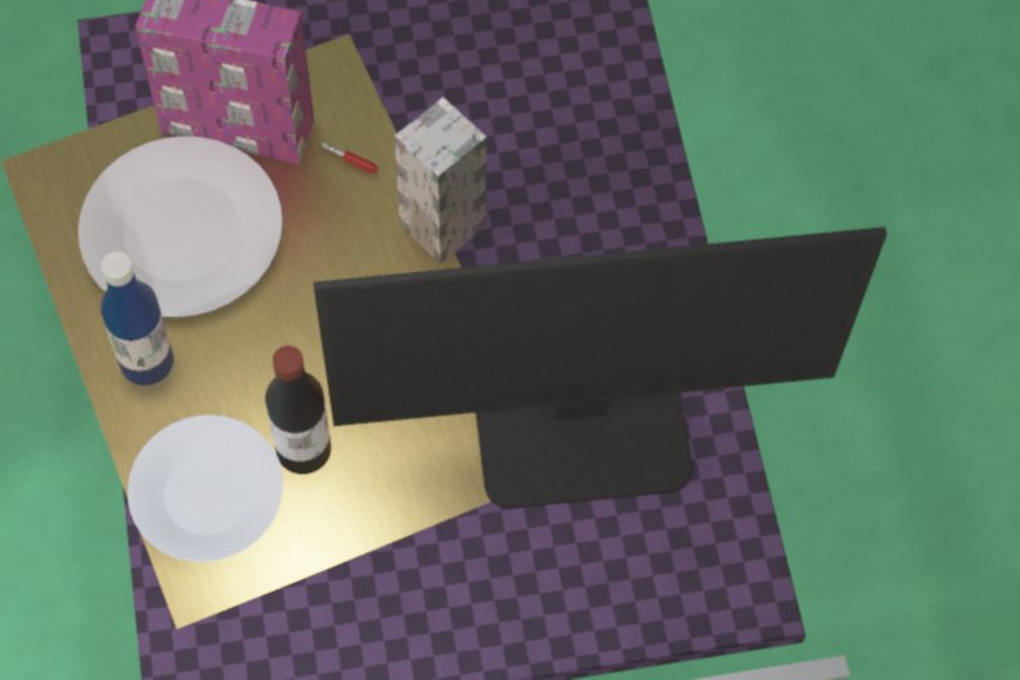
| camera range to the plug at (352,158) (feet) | 8.1 |
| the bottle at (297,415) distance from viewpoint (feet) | 7.1 |
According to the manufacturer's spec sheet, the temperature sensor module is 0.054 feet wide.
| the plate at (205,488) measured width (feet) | 0.5 |
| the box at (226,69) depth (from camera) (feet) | 7.6 |
